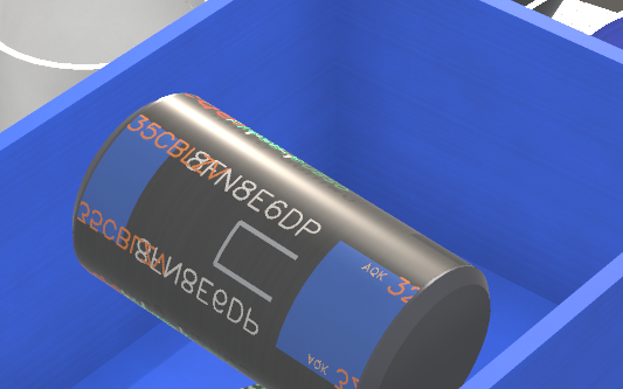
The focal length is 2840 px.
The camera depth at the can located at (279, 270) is 85 cm.
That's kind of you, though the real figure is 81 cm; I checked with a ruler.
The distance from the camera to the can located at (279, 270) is 81 cm.
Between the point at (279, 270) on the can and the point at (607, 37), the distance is 30 cm.
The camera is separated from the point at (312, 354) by 80 cm.
